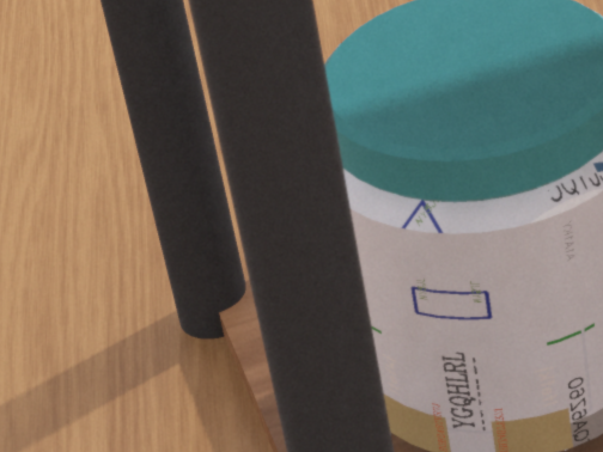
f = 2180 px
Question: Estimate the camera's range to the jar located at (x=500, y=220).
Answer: 495 millimeters

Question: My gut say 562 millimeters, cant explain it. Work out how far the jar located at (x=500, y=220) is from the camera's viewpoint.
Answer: 495 millimeters

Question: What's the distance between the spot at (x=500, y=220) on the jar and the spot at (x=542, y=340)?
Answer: 37 millimeters

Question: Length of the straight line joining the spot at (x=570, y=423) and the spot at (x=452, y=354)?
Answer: 37 millimeters

